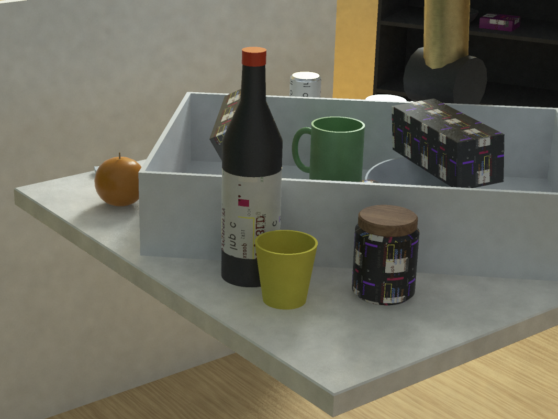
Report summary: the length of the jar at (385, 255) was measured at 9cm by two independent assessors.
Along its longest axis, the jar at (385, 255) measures 9cm.
